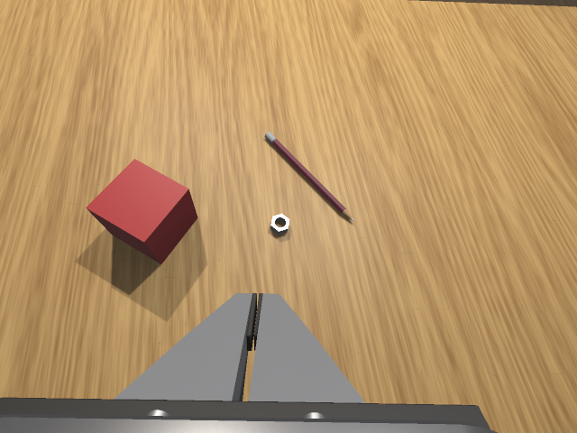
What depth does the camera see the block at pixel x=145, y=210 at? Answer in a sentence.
The camera sees the block at pixel x=145, y=210 at a depth of 235mm.
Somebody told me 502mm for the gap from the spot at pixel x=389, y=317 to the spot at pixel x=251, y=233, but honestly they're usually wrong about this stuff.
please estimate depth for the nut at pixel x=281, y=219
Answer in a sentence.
The distance between the lens and the nut at pixel x=281, y=219 is 298mm.
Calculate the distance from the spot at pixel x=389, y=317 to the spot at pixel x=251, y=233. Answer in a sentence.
Measured point to point, the spot at pixel x=389, y=317 and the spot at pixel x=251, y=233 are 142mm apart.
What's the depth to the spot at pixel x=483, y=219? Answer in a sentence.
The range from the camera to the spot at pixel x=483, y=219 is 330mm.
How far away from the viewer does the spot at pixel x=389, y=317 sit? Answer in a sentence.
The camera is separated from the spot at pixel x=389, y=317 by 274mm.
